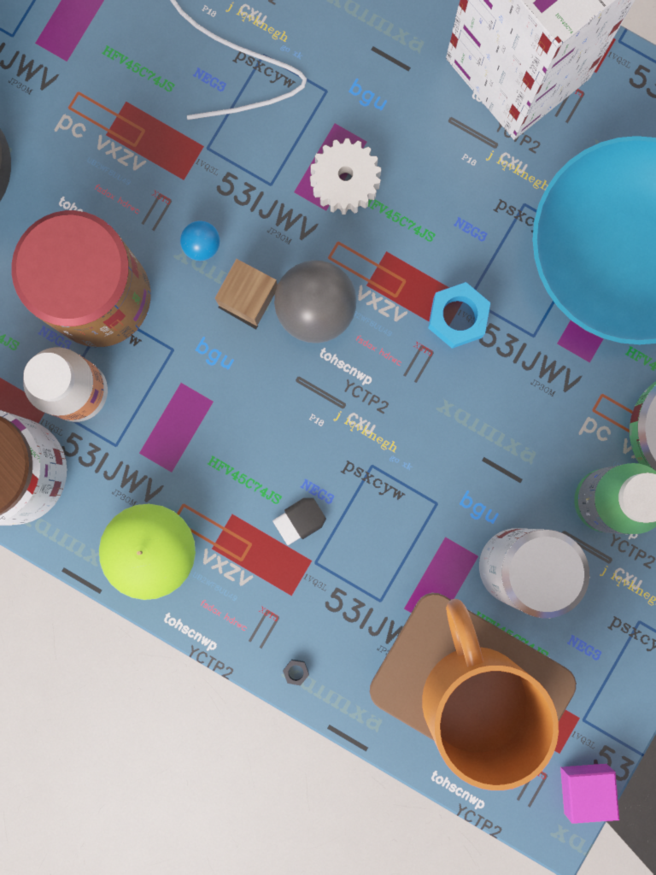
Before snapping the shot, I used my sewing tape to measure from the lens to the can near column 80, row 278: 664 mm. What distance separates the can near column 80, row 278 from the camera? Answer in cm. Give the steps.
Distance: about 66.4 cm, as given
There's nothing to calculate: the depth is 66.4 cm.
